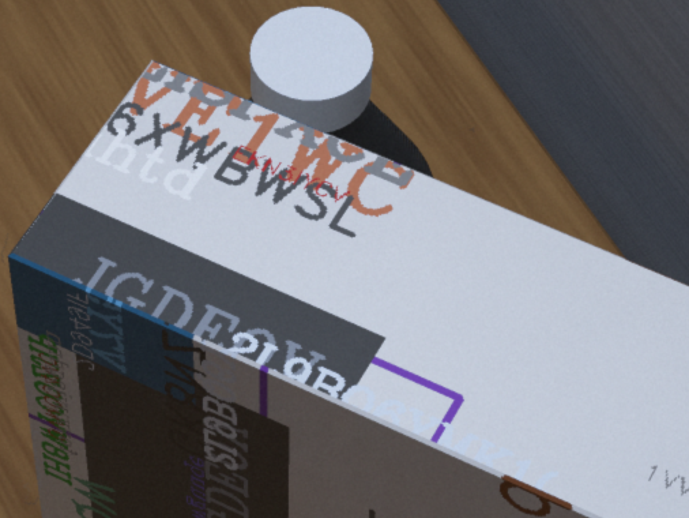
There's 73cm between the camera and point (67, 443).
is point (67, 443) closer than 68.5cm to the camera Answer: no
